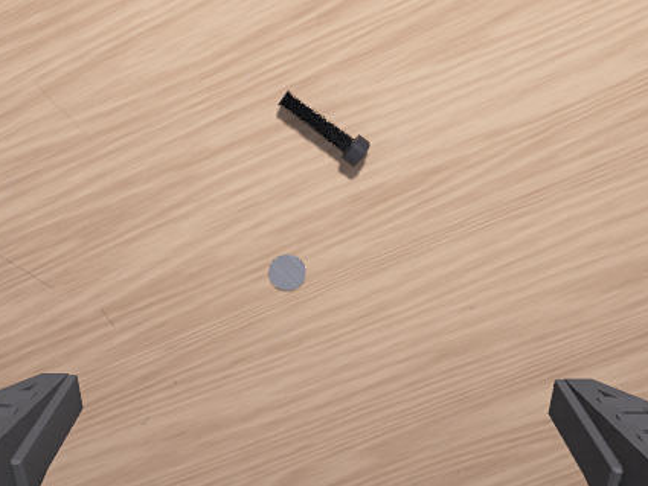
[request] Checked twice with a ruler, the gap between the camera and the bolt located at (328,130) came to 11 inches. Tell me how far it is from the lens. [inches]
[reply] 11
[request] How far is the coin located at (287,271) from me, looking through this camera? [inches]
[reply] 12.1
